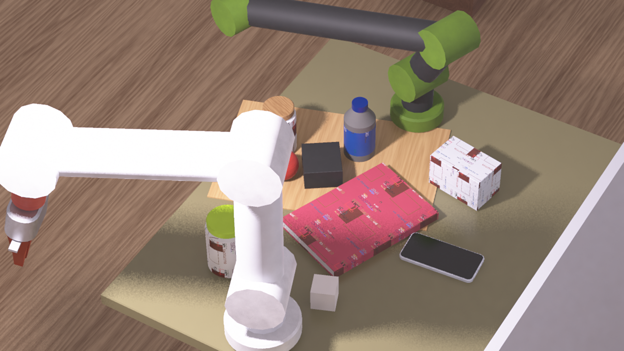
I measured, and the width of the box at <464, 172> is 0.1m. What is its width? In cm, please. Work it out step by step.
True span ≈ 10.0 cm (given)
Answer: 10.0 cm
